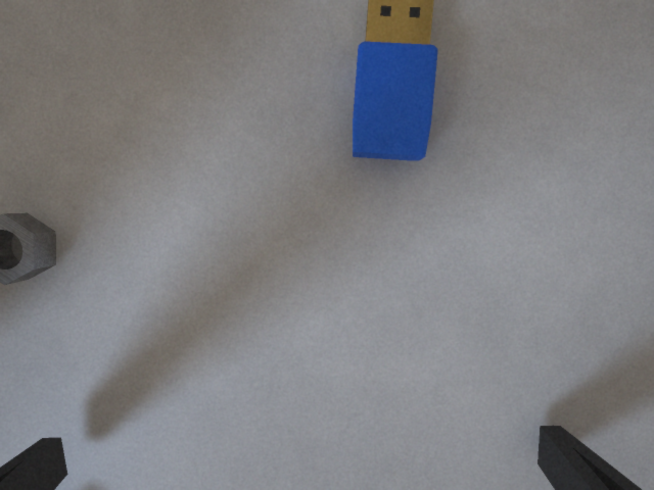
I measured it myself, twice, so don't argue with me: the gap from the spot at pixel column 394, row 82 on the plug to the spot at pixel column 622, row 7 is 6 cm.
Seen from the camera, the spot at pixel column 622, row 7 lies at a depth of 9.9 cm.
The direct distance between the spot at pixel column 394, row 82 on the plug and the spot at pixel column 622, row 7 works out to 6 cm.
